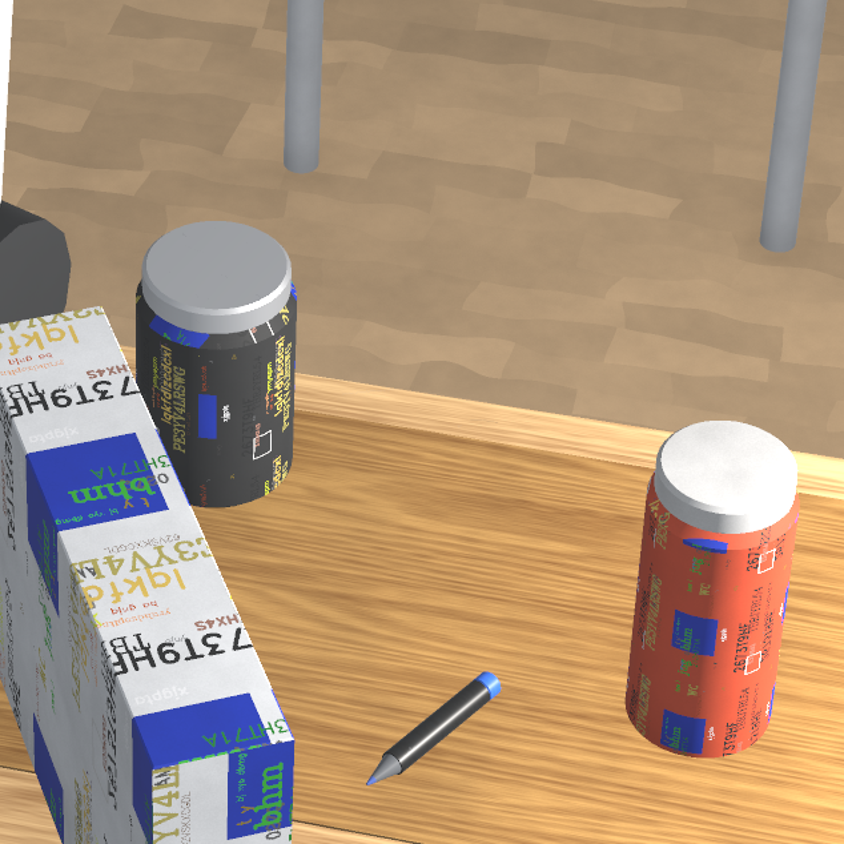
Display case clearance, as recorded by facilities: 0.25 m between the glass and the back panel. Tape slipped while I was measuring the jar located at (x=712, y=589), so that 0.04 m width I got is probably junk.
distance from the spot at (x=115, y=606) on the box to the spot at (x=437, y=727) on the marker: 0.25 m.
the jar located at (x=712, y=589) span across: 0.06 m.
